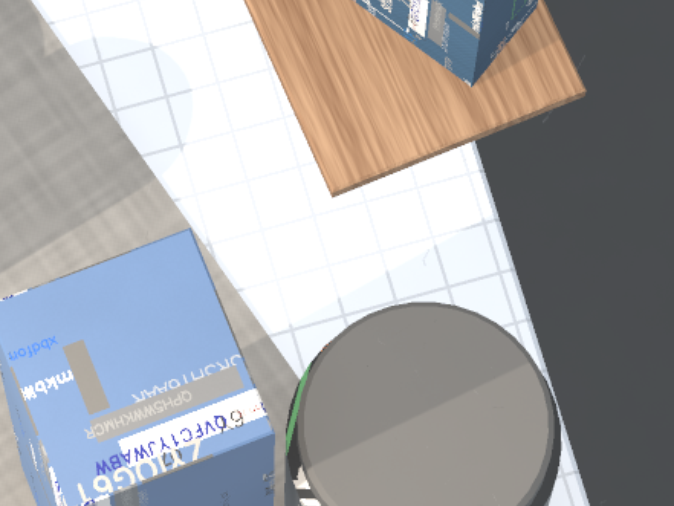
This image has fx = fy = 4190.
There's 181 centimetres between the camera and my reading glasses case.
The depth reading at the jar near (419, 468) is 133 centimetres.
